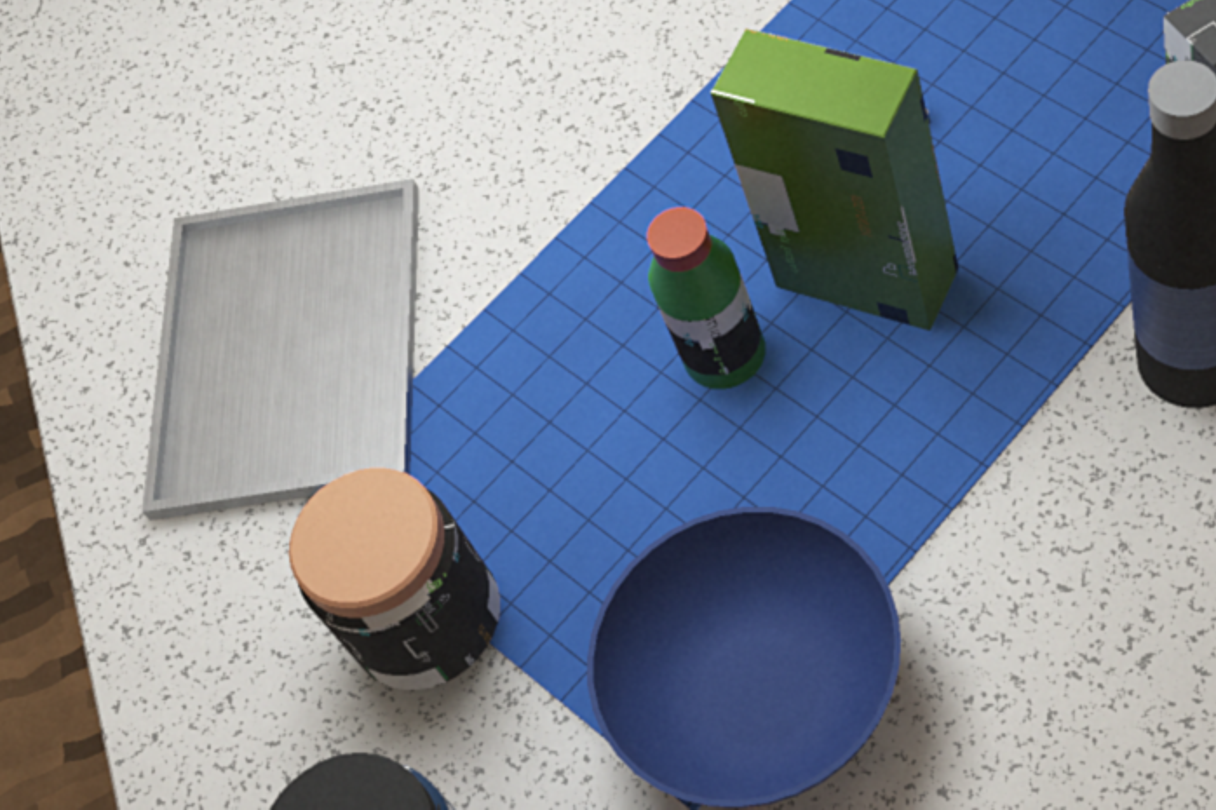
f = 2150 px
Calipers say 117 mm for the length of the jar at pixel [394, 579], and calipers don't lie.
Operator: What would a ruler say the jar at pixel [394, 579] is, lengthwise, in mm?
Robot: 117 mm
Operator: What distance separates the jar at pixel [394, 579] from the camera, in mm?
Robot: Approx. 1006 mm
